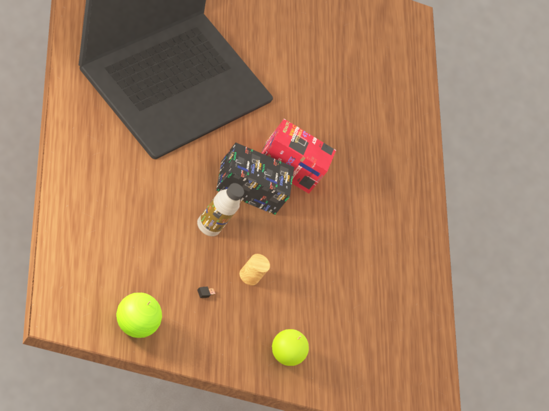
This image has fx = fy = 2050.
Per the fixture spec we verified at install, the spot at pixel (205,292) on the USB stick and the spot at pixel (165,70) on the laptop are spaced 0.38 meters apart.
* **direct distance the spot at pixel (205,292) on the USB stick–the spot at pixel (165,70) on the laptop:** 0.38 meters
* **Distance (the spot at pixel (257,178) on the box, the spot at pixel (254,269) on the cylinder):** 0.15 meters
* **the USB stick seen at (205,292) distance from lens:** 2.8 meters
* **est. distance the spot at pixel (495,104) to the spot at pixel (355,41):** 0.87 meters
